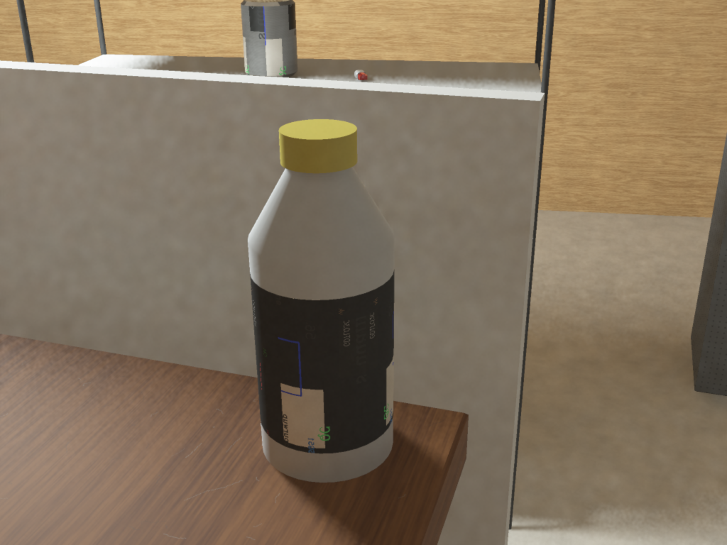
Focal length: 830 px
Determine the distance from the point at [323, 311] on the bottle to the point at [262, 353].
3.9 centimeters
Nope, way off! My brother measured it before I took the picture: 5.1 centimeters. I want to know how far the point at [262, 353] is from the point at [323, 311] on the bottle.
5.1 centimeters
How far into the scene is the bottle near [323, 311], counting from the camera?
41.3 centimeters
